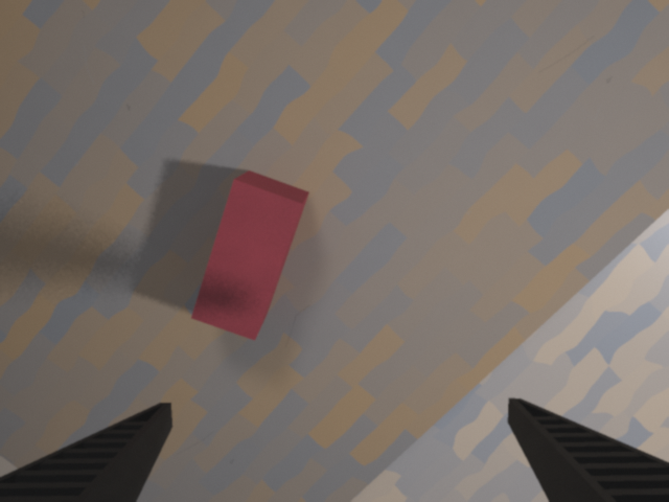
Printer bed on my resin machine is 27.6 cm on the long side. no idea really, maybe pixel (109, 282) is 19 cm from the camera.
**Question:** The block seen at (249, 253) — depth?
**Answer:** around 21.3 cm

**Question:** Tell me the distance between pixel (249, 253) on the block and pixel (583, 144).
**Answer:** around 13.8 cm

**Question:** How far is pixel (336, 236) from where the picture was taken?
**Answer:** around 23.9 cm

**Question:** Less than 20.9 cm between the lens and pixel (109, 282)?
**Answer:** no

